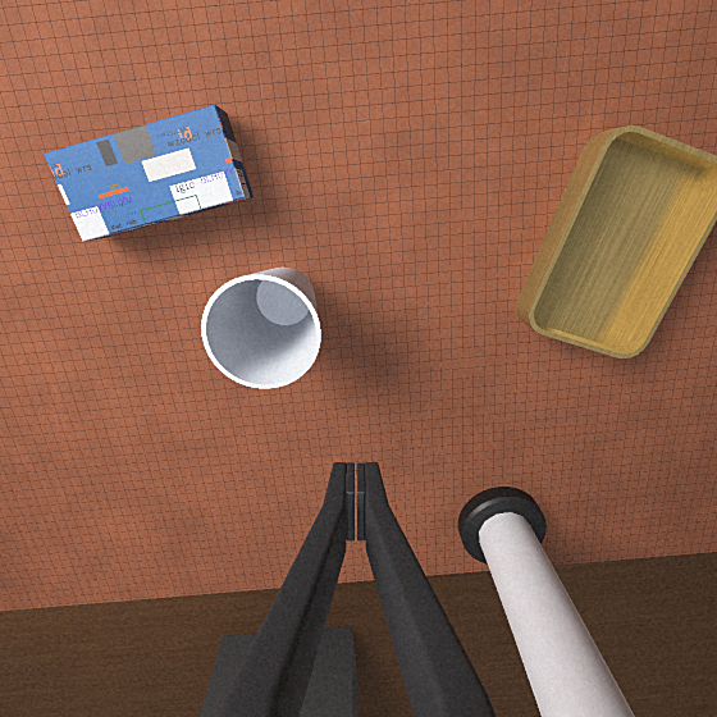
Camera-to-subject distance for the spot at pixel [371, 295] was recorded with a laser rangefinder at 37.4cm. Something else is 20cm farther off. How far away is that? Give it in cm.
57.4cm.
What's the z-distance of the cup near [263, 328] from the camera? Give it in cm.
35.7cm.
